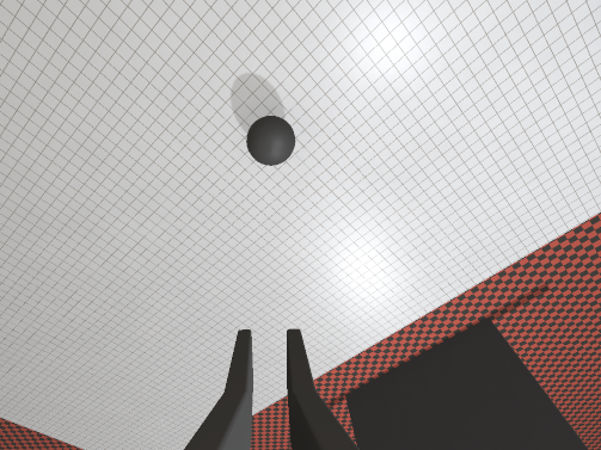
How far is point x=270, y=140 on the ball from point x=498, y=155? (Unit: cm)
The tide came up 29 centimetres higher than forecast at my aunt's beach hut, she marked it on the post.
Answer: 30.6 centimetres or so.
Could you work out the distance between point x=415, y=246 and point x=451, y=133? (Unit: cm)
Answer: It comes to 17.4 centimetres.
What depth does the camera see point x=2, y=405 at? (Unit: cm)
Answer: 65 centimetres from the camera.
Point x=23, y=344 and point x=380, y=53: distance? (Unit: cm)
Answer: Straight line: 72.5 centimetres.
